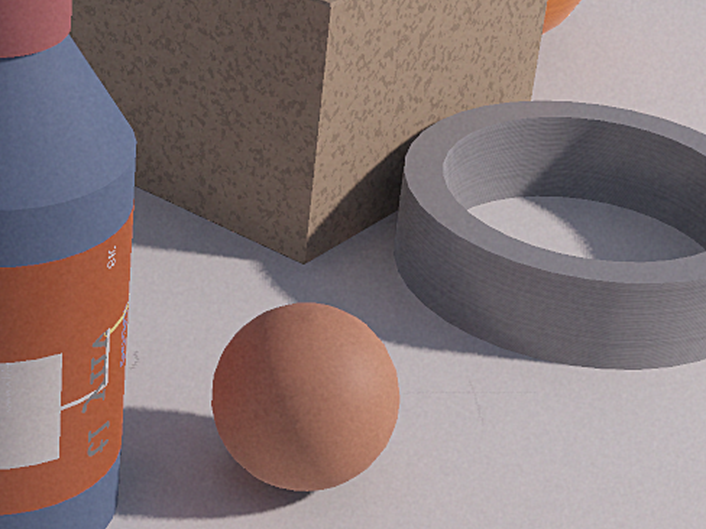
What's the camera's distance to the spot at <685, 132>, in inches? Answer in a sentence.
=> That's 22 inches.
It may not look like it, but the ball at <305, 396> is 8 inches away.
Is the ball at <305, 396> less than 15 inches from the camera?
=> Yes
